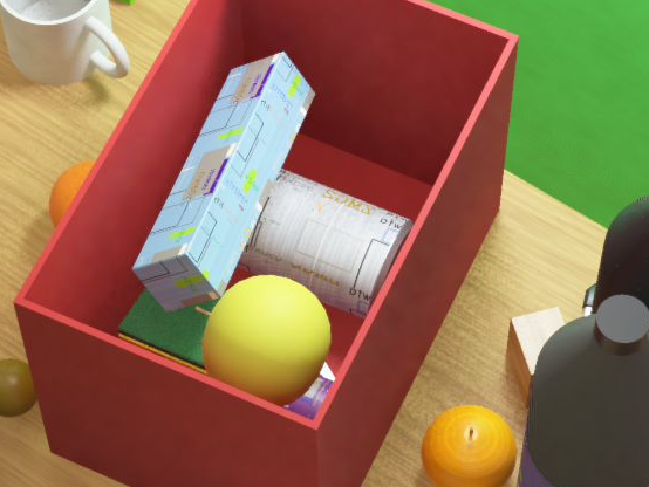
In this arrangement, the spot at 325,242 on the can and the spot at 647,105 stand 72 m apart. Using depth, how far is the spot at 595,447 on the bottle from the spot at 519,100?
106 cm
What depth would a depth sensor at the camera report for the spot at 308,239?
170 cm
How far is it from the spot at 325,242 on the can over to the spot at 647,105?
Roughly 72 cm. The 72 m figure must have the wrong number or unit.
